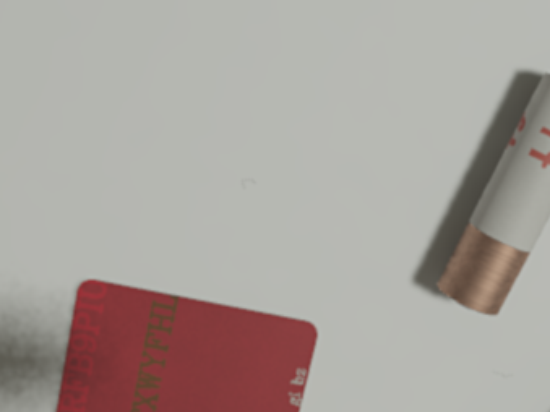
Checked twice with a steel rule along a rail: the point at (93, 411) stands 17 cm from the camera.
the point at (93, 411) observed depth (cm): 17
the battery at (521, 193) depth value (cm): 15
